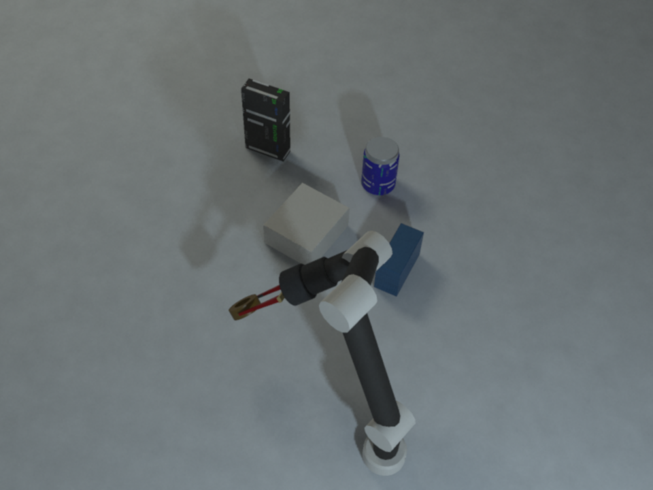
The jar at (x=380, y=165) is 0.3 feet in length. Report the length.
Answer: 0.3 feet
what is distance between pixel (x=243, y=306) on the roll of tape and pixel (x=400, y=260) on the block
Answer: 0.8 feet
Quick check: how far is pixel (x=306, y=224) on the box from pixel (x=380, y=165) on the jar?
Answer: 0.5 feet
